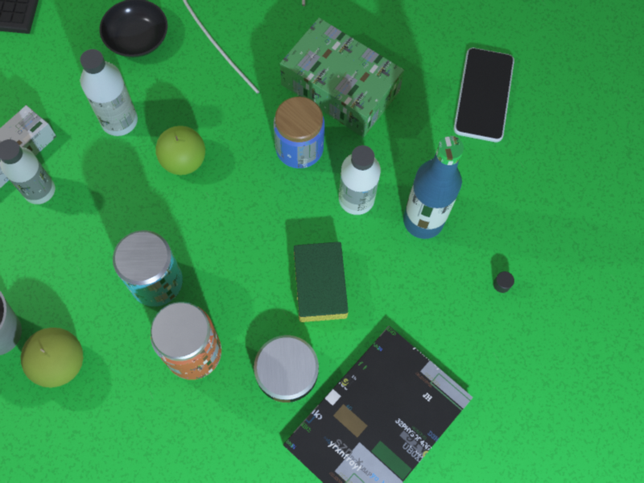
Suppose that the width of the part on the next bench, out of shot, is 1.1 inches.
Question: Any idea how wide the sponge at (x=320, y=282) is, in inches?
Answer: 2.6

